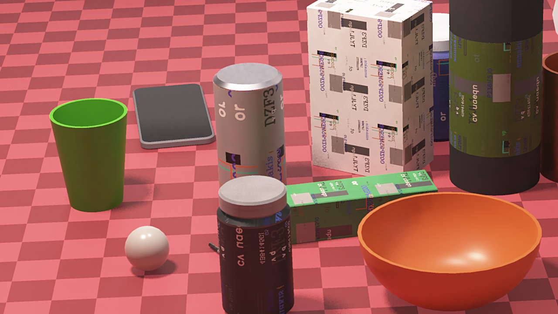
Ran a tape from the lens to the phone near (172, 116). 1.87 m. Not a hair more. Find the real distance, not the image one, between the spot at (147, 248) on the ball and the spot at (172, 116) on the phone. 0.36 m.
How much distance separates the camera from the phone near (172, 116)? 1.87 m.
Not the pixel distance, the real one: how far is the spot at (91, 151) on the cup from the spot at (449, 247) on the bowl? 0.35 m.
